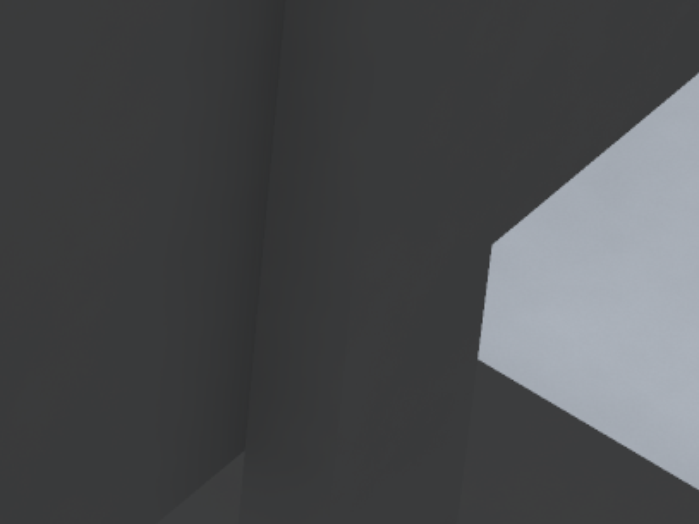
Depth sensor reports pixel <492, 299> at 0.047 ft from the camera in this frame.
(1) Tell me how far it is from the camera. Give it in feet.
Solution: That 0.047 ft doesn't fit this picture. I'd estimate 5.1 ft.
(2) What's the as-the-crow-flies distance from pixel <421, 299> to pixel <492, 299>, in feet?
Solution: 0.7 ft
